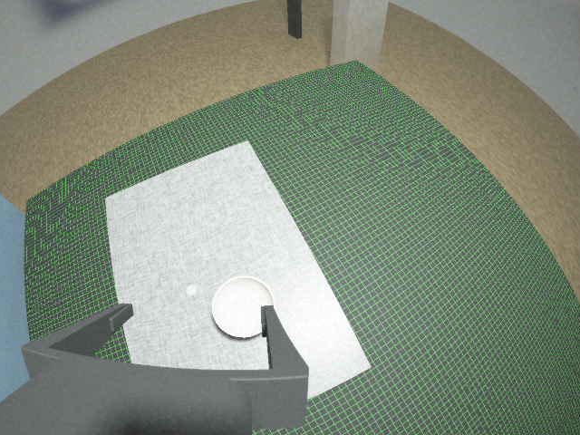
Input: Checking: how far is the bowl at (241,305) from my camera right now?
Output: 41.9 centimeters, roughly.
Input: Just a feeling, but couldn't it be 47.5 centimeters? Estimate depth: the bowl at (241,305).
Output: Approximately 41.9 centimeters.
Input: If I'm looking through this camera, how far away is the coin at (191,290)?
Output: The coin at (191,290) sits about 43 centimeters away.
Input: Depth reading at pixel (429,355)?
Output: About 38.1 centimeters from the camera.
